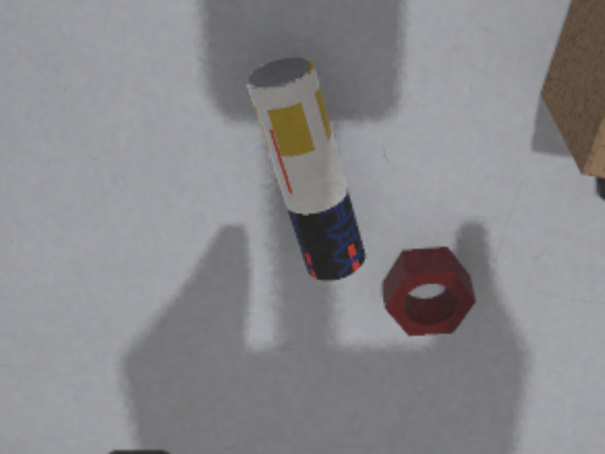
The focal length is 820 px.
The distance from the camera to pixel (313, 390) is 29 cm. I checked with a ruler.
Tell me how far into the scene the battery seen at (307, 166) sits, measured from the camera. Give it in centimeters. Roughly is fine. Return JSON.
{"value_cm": 22}

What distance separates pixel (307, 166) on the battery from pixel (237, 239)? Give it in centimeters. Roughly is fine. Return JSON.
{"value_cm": 5}

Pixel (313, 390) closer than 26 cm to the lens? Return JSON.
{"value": false}

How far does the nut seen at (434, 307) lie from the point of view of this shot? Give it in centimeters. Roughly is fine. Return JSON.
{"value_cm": 26}

